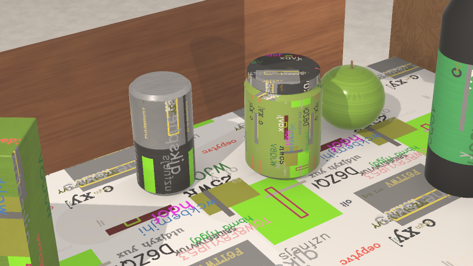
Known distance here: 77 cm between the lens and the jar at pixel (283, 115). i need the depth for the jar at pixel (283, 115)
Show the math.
Depth = 77.0 cm (from the question)
So the depth is 77.0 cm.
